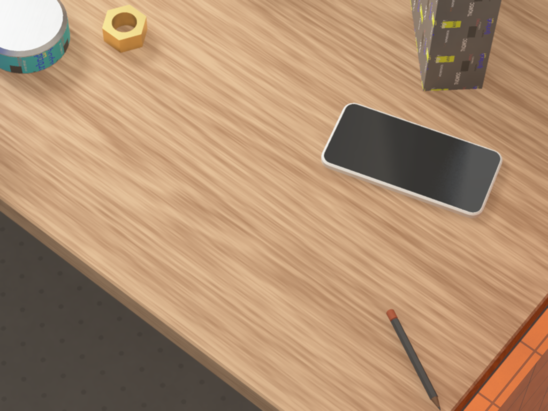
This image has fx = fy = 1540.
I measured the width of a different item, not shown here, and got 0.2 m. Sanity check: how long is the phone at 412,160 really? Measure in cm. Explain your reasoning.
Distance from the camera ≈ 142.2 cm
Opposite edges: (332, 131), (492, 187)
Size in pixels = √((492 − 332)² + (187 − 131)²) = 170 px
Real size = distance from the camera × size in pixels / focal length = 142.2 × 170 / 1540 = 15.7 cm
